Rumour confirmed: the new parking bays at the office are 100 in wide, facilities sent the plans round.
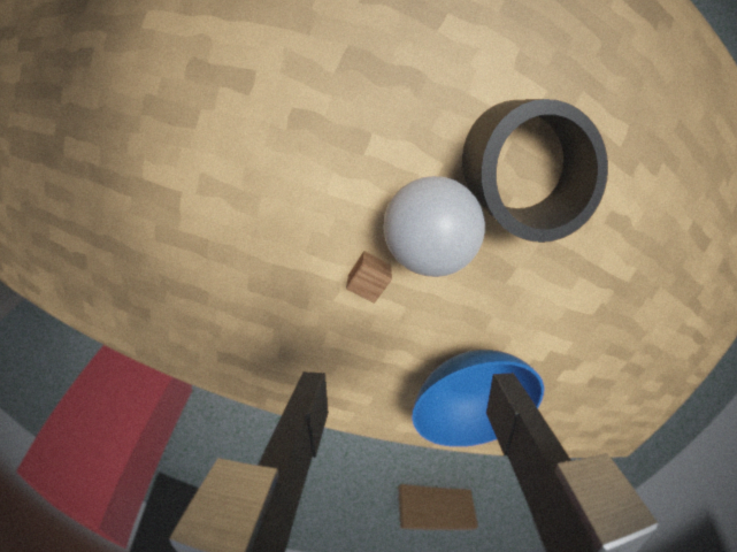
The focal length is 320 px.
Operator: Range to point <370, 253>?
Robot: 10.1 in
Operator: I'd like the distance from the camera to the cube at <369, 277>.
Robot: 9.4 in
